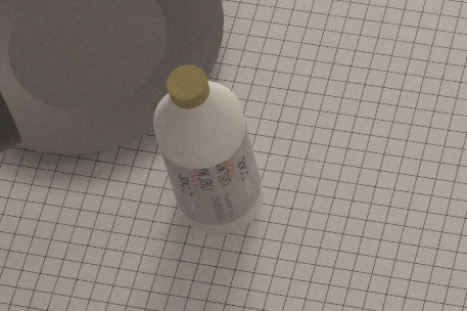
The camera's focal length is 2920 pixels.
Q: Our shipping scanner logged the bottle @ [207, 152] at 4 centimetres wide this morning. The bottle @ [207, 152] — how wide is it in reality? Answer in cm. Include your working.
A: Real span = 4.0 cm (from the question)
So the width is 4.0 cm.
